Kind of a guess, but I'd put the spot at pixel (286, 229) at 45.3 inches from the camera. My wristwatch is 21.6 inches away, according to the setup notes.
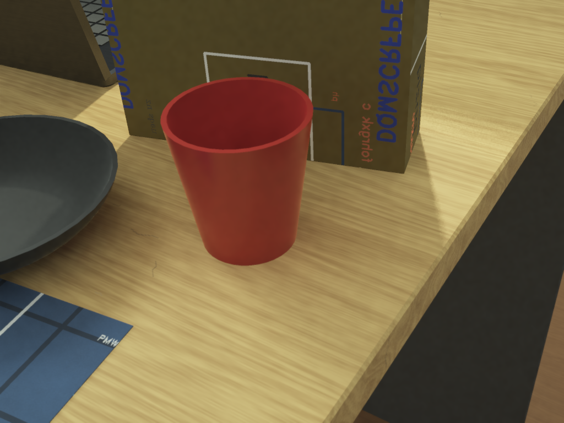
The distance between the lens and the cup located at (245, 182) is 13.2 inches.
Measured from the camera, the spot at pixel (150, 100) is 18.5 inches away.
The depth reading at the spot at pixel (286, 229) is 14.7 inches.
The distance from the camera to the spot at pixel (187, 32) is 16.9 inches.
